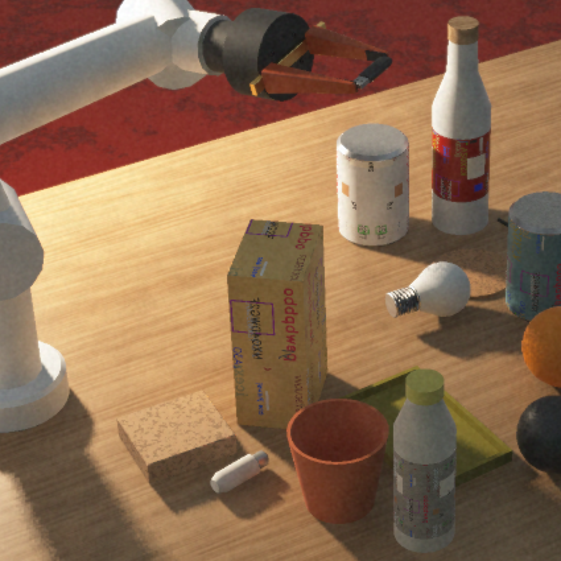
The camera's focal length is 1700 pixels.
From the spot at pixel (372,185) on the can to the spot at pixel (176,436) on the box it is 0.37 metres.
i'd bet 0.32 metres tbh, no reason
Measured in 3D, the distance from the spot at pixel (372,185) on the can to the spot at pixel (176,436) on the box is 0.37 metres.
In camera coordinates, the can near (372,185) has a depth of 1.71 metres.
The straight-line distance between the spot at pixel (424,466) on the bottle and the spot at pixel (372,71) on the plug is 0.38 metres.
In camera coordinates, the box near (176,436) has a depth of 1.49 metres.
